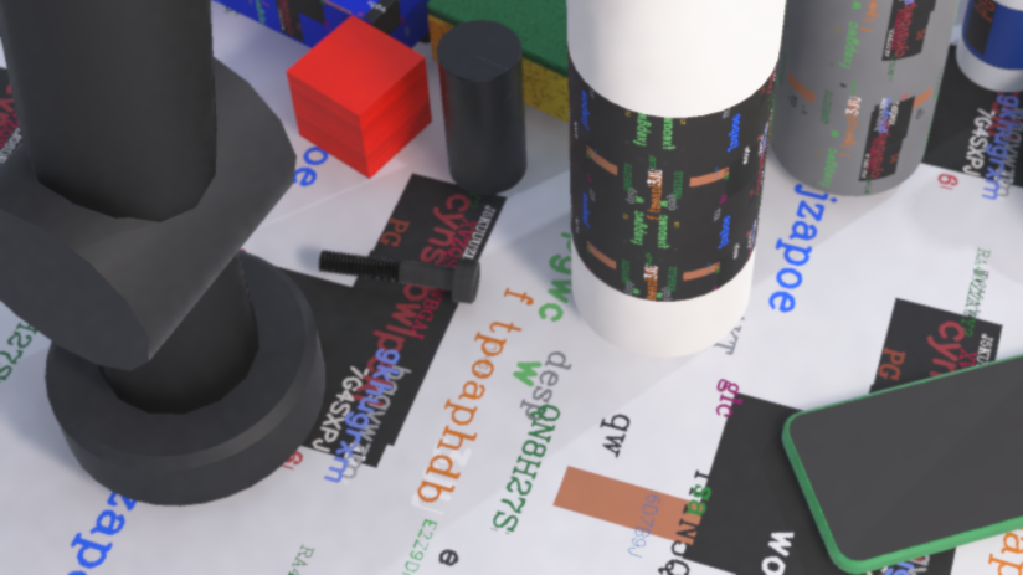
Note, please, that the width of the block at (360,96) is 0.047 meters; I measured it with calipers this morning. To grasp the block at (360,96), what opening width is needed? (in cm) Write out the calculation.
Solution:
Actual span = 4.7 cm, as given
So the width is 4.7 cm.
